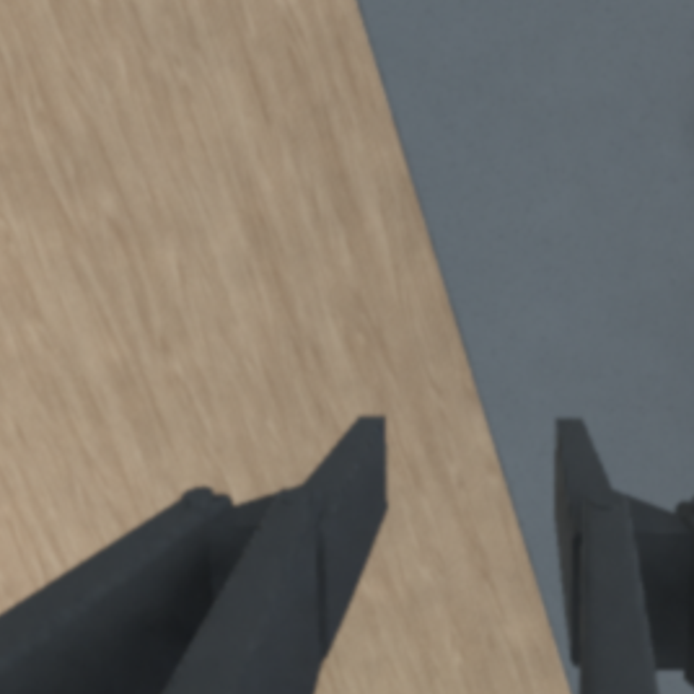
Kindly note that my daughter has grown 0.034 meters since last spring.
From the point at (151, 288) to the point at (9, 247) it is 0.199 meters.
